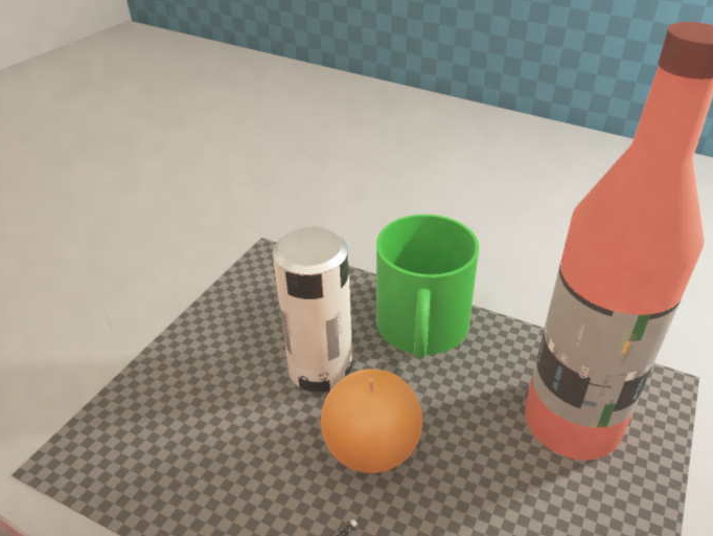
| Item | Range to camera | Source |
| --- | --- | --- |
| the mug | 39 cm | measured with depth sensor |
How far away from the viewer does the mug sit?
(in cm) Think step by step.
Distance ≈ 39.0 cm (from the question)
Answer: 39.0 cm
